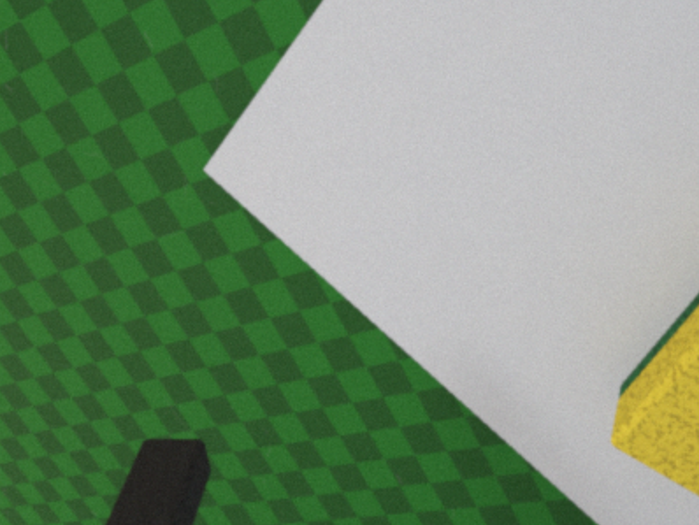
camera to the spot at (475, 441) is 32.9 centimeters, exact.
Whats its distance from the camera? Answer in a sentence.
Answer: It's 32.9 centimeters, as stated.
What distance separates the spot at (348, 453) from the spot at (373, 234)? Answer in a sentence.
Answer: I get 12.2 centimeters.
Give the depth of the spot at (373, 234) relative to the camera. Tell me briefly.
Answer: Depth: 29.5 centimeters.
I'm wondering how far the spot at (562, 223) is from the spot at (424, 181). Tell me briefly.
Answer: Straight line: 5.1 centimeters.
